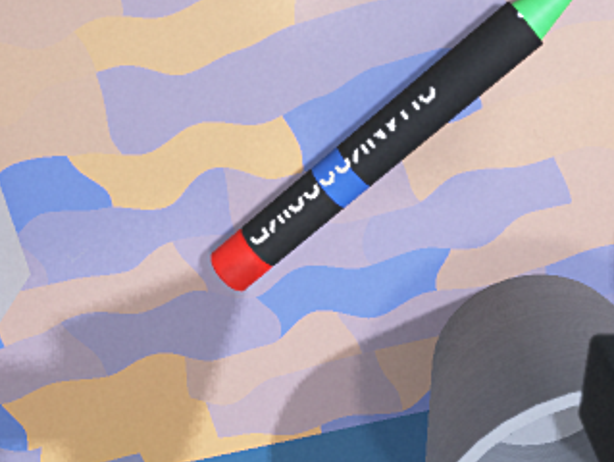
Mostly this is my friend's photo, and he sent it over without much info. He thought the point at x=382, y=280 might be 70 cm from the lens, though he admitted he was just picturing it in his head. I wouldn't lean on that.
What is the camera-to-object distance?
26 cm.
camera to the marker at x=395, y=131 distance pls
23 cm.
